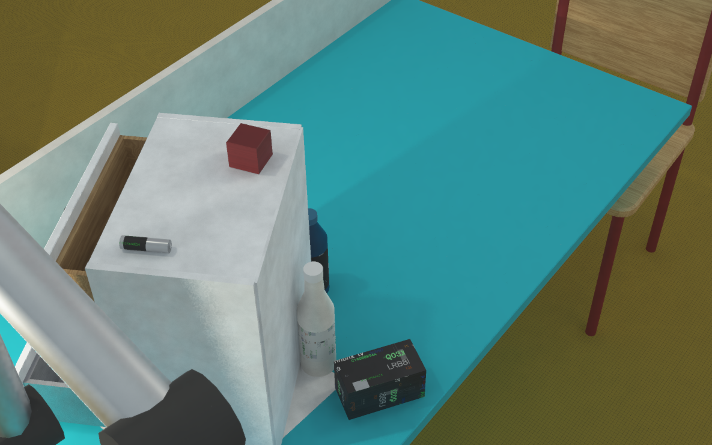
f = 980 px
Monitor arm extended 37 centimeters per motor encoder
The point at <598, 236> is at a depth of 285 centimeters.
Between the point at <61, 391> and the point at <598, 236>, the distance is 179 centimeters.
